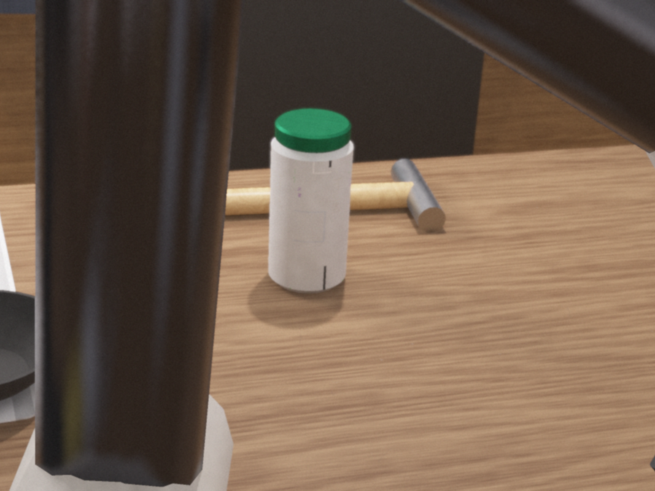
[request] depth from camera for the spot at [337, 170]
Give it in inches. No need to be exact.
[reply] about 36 inches
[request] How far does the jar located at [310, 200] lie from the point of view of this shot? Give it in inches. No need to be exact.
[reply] about 36 inches
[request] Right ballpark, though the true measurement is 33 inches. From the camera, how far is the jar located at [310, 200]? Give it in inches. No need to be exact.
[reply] 33 inches
